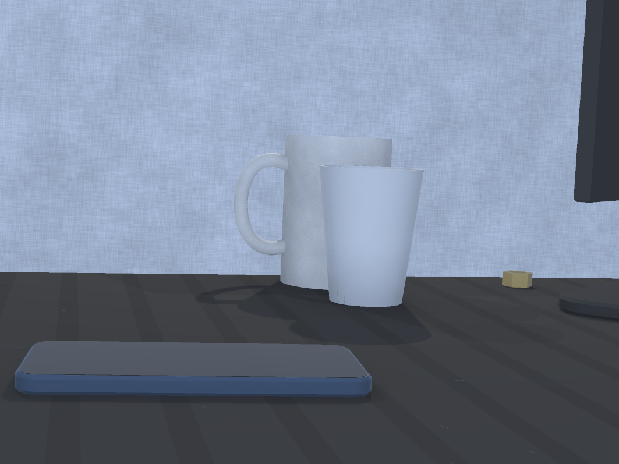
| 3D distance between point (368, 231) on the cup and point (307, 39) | 20.4 inches |
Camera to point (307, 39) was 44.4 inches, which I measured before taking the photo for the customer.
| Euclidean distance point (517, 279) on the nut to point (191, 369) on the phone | 15.7 inches |
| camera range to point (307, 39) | 44.4 inches |
